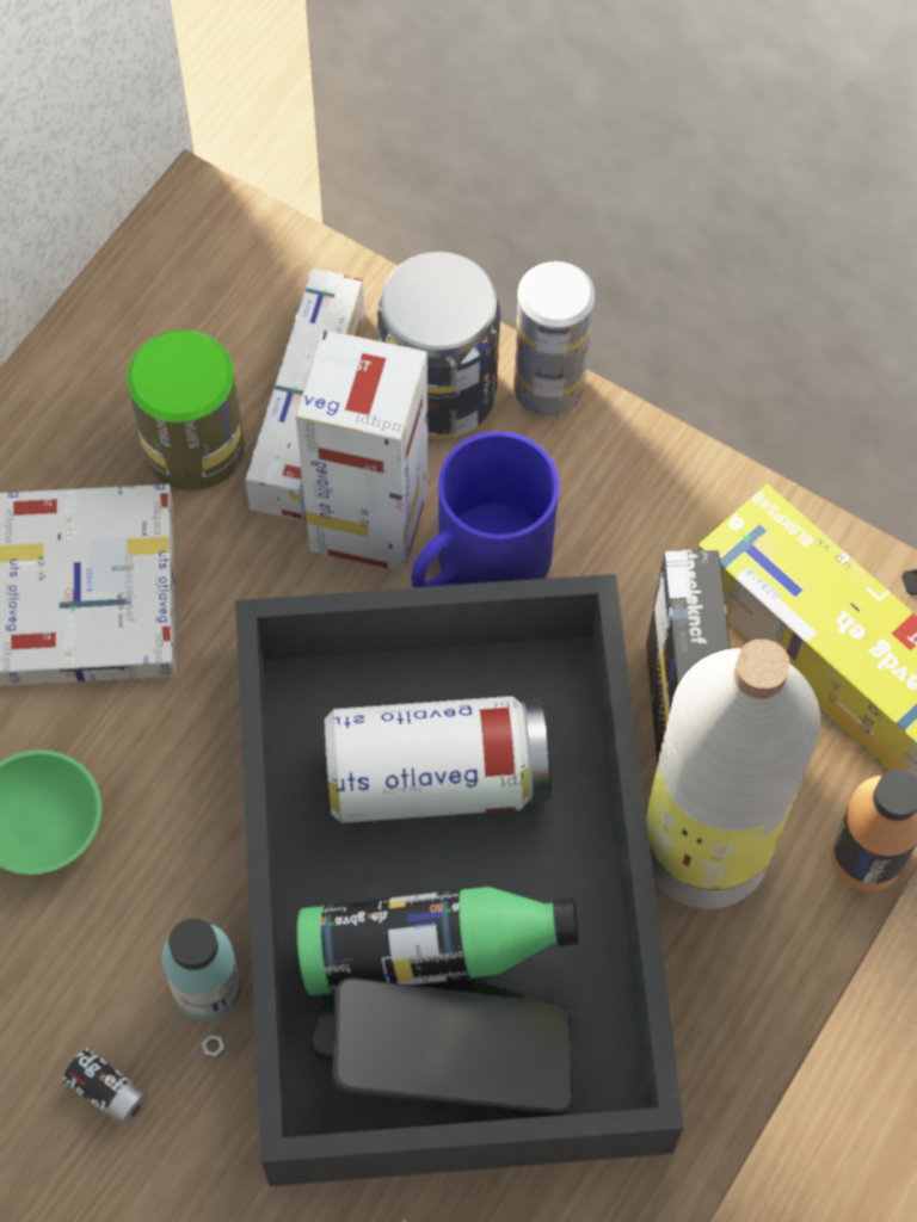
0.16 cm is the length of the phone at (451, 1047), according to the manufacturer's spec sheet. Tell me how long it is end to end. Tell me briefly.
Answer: That 0.16 cm doesn't fit this picture. I'd estimate 0.16 metres.
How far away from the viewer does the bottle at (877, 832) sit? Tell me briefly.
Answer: I'd say 1.51 metres.
